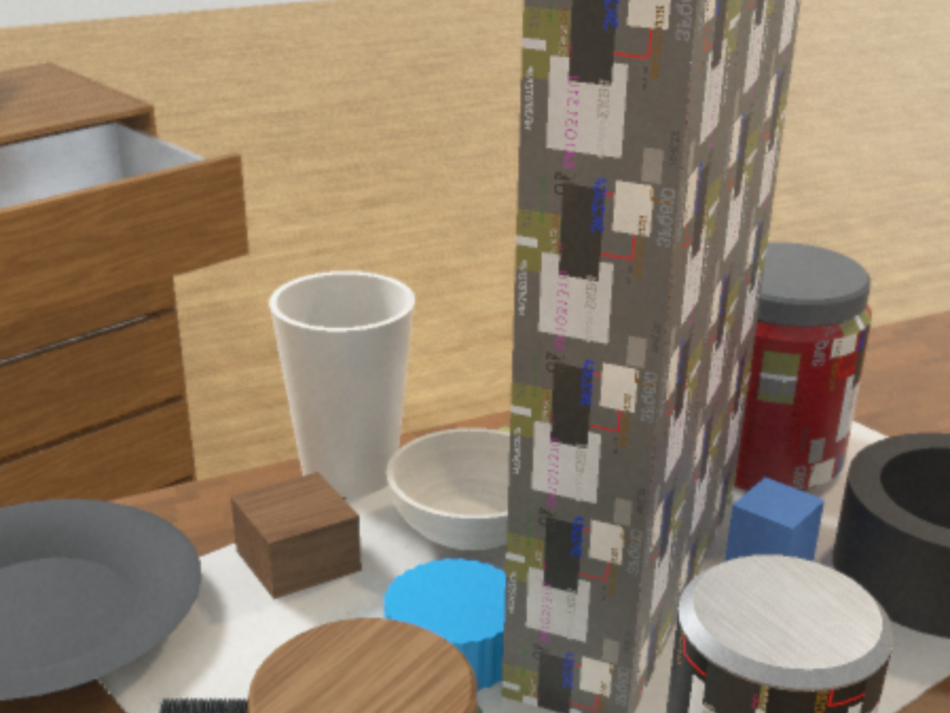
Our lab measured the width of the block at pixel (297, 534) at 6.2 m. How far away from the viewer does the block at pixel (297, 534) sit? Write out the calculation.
6.2 m can't be right, so I'll go by the picture.
True size ≈ 6.2 cm
Endpoints: (238, 551), (358, 517)
Apparent size = sqrt((358 - 238)^2 + (551 - 517)^2) = 125 px
Focal length ≈ 1310 px
Distance from the camera = focal length * true size / apparent size = 1310 * 6.2 / 125 = 65.0 cm
